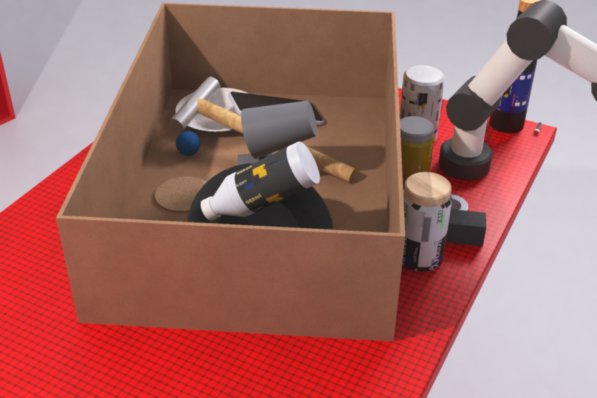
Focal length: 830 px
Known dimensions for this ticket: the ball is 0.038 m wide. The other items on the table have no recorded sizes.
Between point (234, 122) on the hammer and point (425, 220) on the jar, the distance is 0.404 m.
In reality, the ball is 0.038 m wide.
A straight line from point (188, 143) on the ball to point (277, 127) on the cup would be 0.196 m long.
